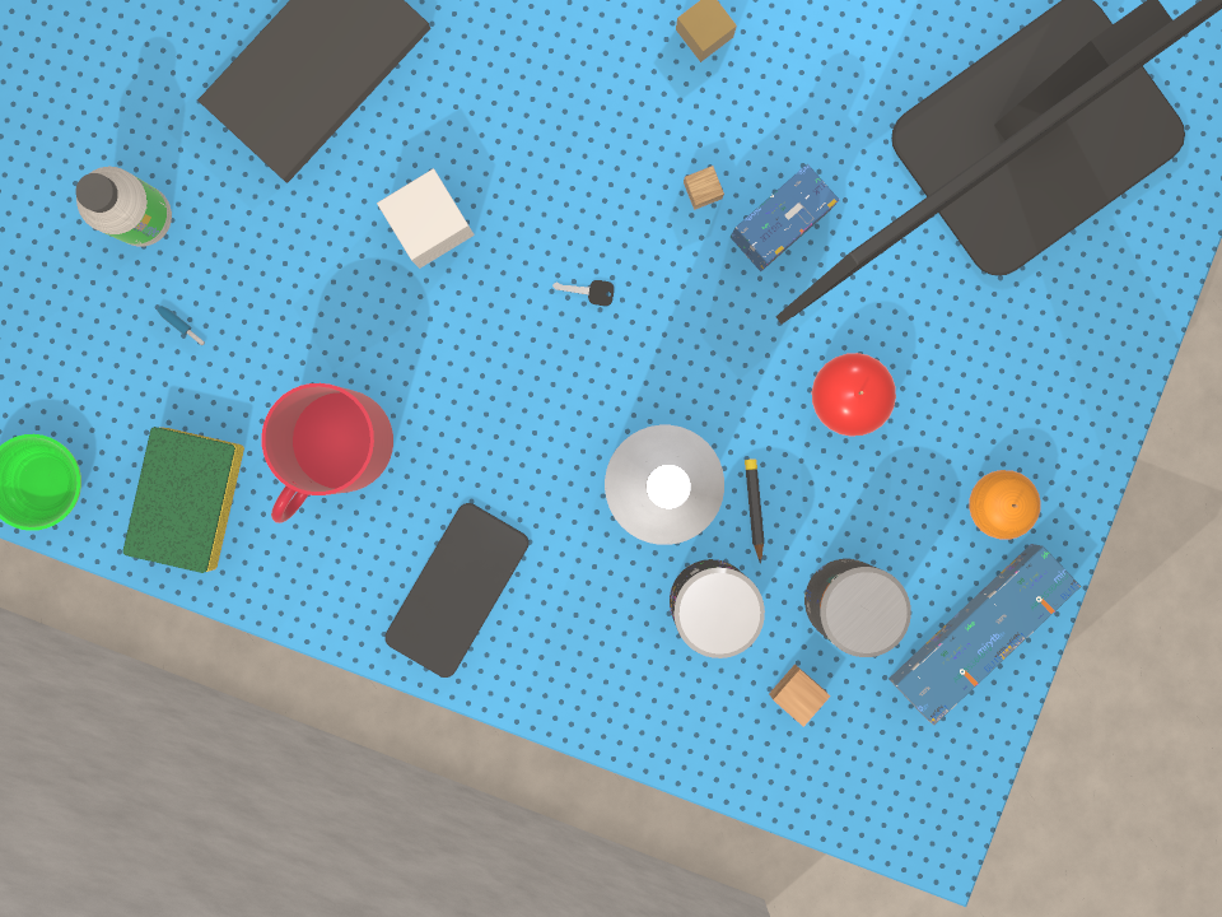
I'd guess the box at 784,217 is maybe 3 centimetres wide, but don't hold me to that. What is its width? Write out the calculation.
Depth: about 128.6 cm
Edges: (767, 198), (800, 236)
Span in the image = sqrt((800 - 767)^2 + (236 - 198)^2) = 50 px
Focal length: about 1520 px
True span = depth * span in the image / focal length = 128.6 * 50 / 1520 = 4.2 cm
